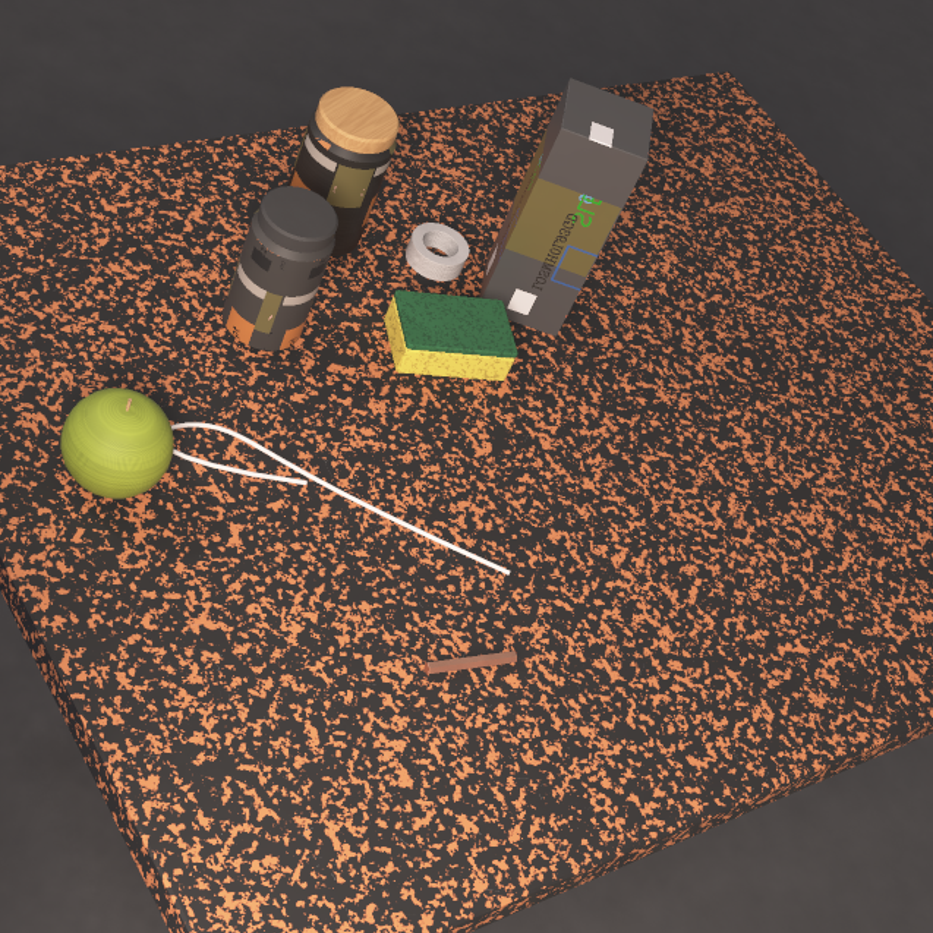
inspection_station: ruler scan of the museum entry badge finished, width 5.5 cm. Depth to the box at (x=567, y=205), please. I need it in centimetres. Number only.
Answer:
145
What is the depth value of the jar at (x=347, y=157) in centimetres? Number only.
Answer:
144
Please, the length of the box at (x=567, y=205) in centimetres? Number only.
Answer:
21
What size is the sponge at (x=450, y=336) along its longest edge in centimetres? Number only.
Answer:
10
